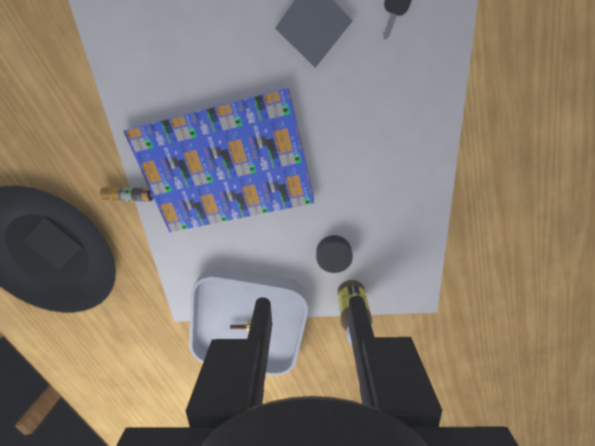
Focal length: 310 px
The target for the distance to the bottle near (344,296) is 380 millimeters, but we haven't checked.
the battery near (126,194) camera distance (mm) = 410
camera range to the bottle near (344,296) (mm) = 446
